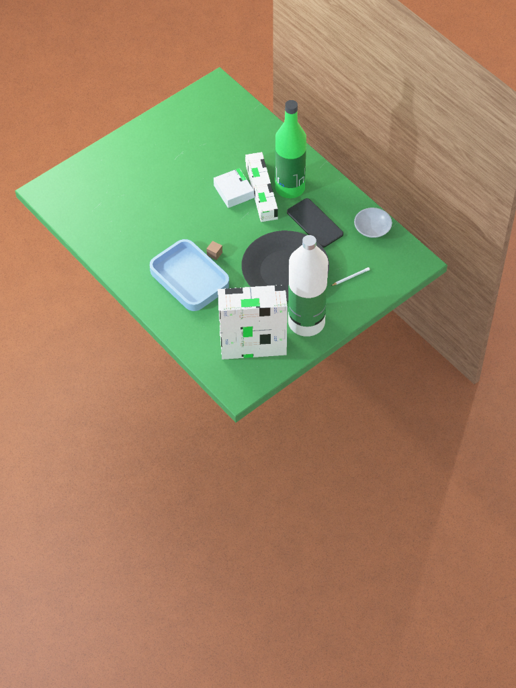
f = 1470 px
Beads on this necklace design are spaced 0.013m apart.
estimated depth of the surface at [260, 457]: 4.1m
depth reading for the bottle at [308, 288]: 3.3m
